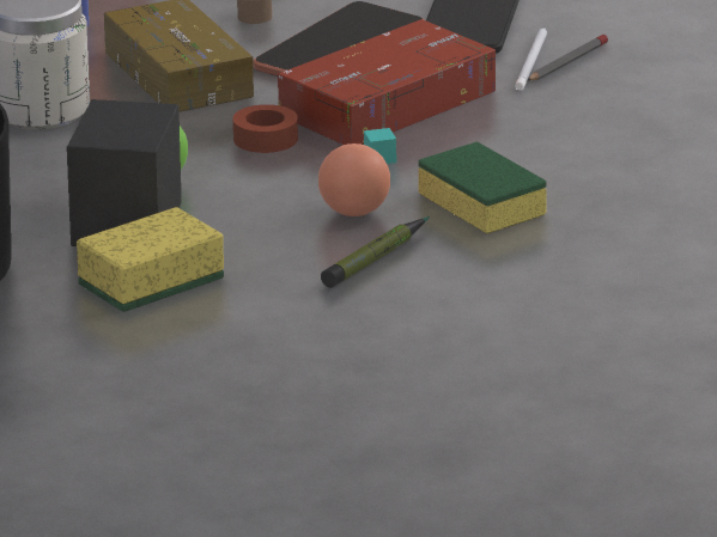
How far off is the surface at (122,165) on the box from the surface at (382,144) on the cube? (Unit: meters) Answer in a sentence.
The vector from the surface at (382,144) on the cube to the surface at (122,165) on the box has a length of 0.26 meters.

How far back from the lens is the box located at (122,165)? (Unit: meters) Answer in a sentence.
The depth of the box located at (122,165) is 3.21 meters.

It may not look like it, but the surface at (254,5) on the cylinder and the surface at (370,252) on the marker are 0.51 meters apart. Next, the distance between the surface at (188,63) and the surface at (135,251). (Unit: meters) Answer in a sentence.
Taking depth into account, the surface at (188,63) and the surface at (135,251) are 0.37 meters apart.

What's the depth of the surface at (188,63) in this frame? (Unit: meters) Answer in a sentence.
The surface at (188,63) is at a depth of 3.68 meters.

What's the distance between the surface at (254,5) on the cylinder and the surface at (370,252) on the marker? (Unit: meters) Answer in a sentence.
The distance from the surface at (254,5) on the cylinder to the surface at (370,252) on the marker is 0.51 meters.

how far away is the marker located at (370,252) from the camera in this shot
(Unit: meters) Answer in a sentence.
Along the camera's viewing axis, the marker located at (370,252) is 3.4 meters out.

